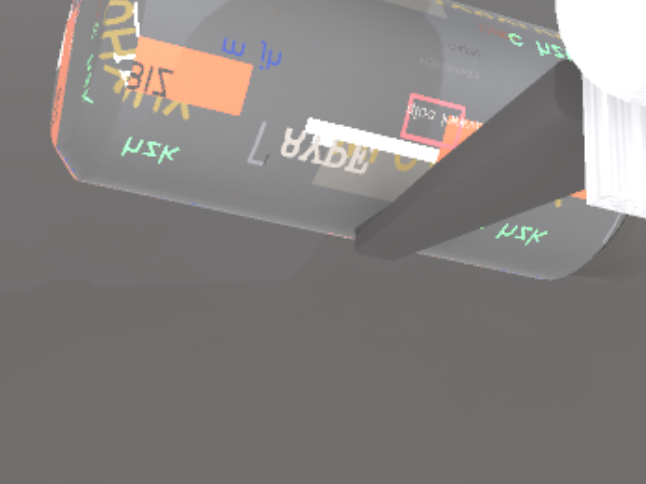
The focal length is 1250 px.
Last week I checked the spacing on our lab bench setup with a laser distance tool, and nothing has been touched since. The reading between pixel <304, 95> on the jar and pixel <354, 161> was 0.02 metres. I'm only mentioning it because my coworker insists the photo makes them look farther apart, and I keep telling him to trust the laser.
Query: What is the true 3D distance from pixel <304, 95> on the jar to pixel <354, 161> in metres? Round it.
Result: 0.02 metres.
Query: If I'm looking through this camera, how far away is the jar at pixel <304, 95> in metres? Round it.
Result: 0.27 metres.
